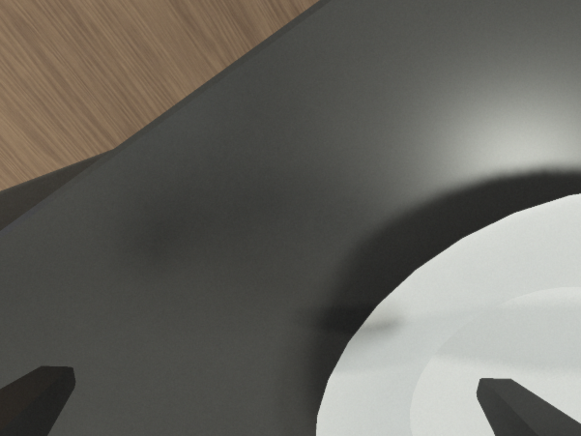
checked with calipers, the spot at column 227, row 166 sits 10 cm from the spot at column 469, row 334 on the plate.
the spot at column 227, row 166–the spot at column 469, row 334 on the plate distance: 10 cm
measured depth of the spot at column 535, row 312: 12.5 cm
